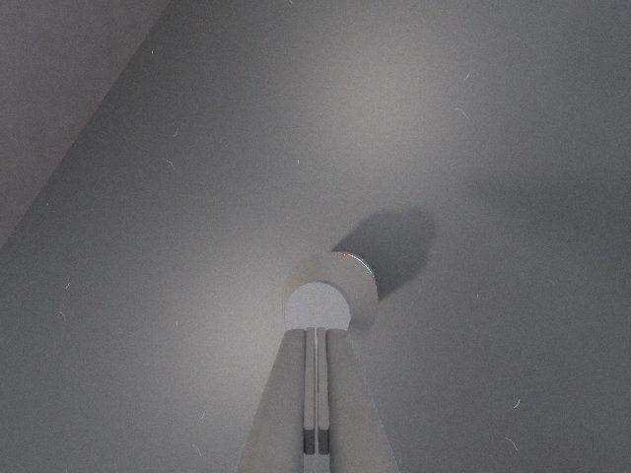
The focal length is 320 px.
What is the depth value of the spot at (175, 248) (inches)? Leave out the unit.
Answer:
12
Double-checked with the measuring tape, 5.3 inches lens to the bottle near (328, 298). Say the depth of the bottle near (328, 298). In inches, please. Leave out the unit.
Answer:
5.3
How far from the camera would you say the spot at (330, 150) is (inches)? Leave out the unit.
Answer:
10.2
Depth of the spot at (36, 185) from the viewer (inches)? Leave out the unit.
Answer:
20.1
